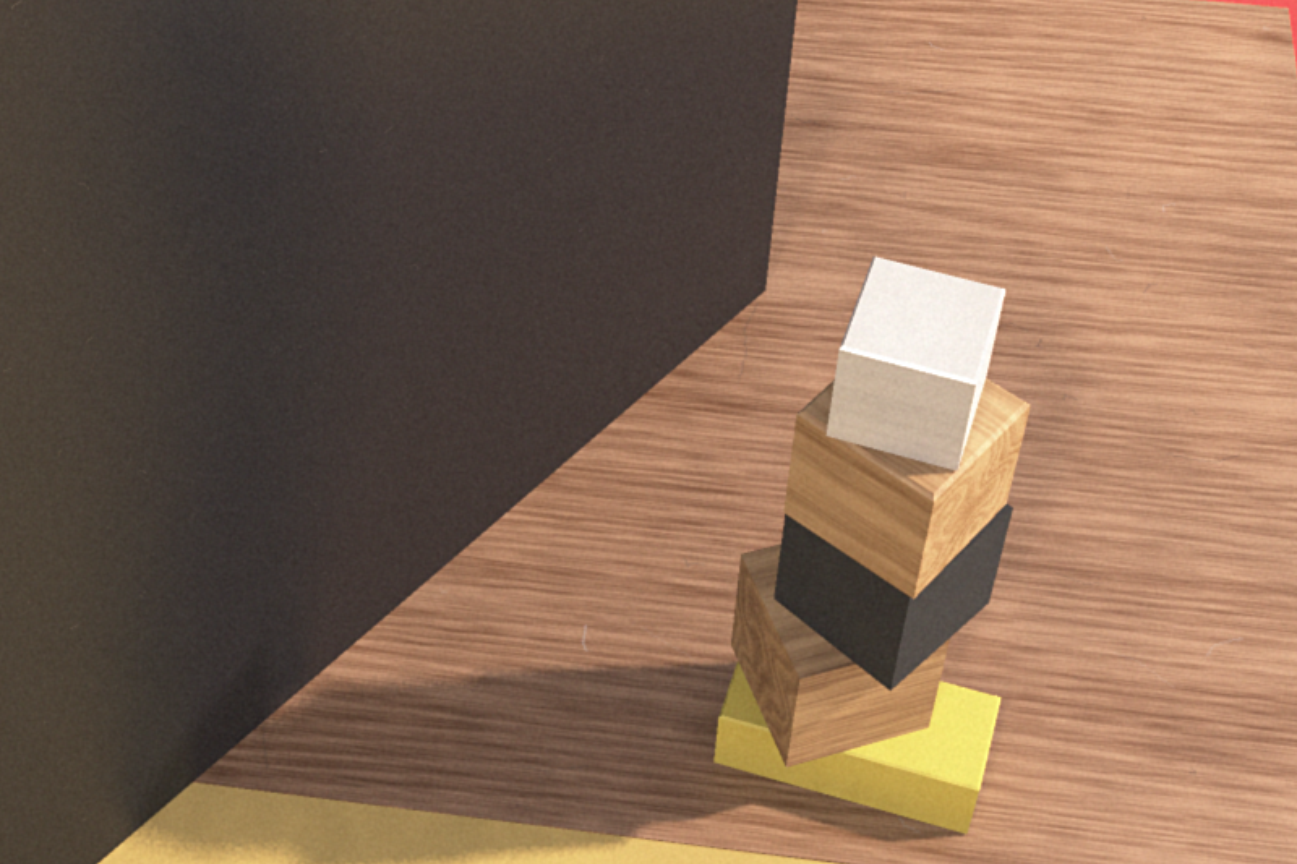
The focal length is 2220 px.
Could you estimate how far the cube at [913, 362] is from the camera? It's roughly 399 millimetres from the lens.
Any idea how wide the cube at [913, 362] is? That'd be about 26 millimetres.
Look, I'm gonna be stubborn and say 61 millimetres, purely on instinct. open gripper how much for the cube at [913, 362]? Something like 26 millimetres.
